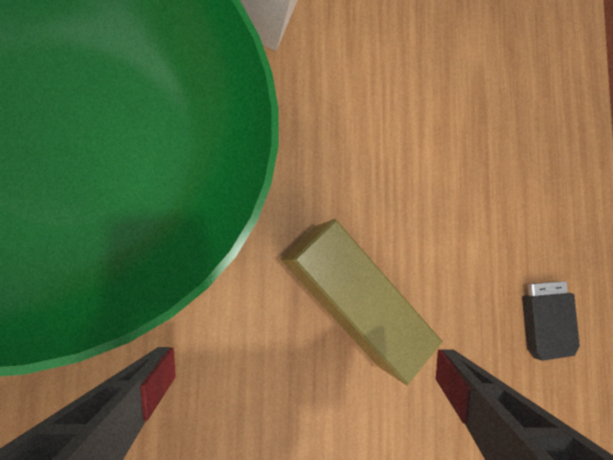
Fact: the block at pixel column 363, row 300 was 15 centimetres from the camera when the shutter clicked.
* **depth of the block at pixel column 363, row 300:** 15 centimetres
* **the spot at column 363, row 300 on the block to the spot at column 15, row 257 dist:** 15 centimetres
